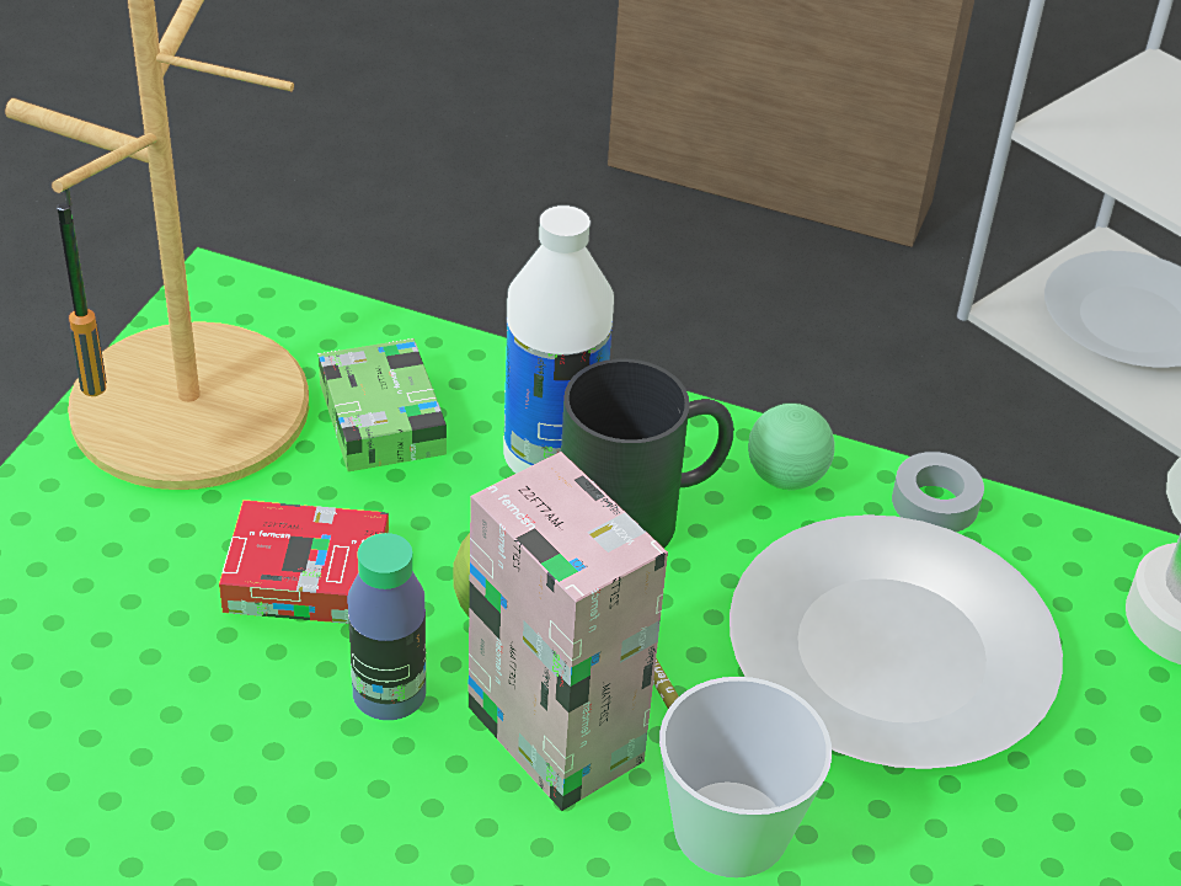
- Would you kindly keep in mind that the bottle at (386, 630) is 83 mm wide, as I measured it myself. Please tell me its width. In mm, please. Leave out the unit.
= 83
